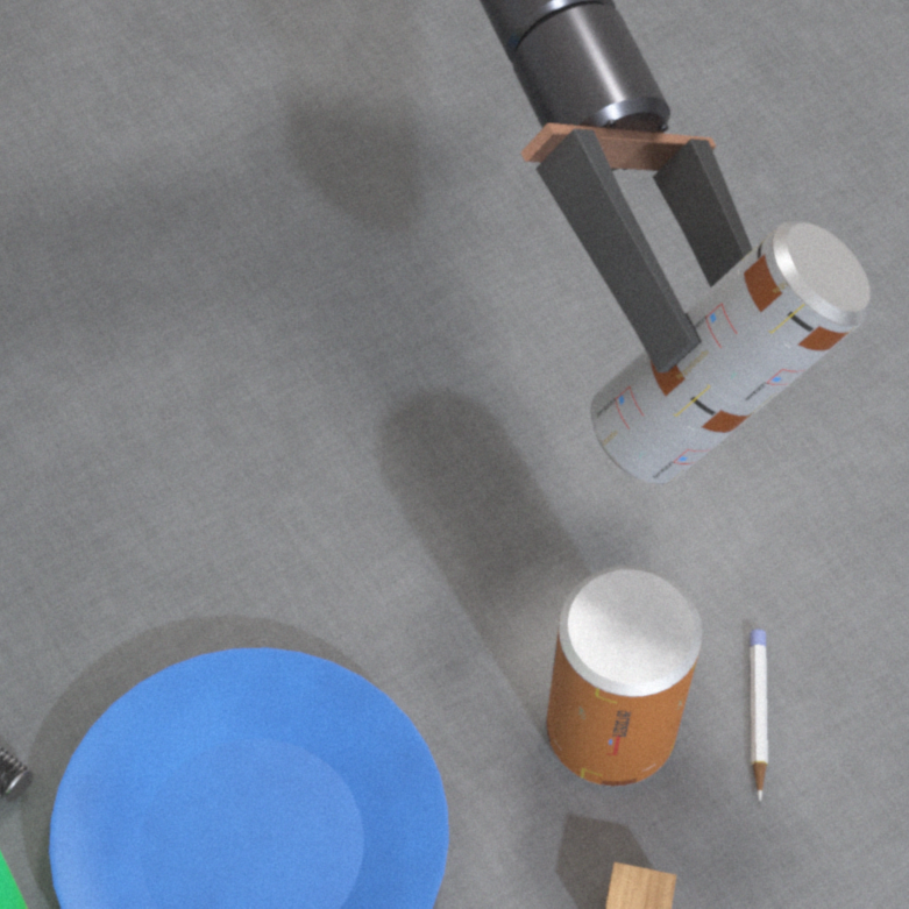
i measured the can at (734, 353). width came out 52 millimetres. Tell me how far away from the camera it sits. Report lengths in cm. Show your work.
Actual size ~ 5.2 cm (as stated)
Endpoints: (689, 307), (769, 400)
Size in pixels = sqrt((769 - 689)**2 + (400 - 307)**2) = 123 px
Focal length ~ 2230 px
Depth = focal length * actual size / size in pixels = 2230 * 5.2 / 123 = 94.3 cm
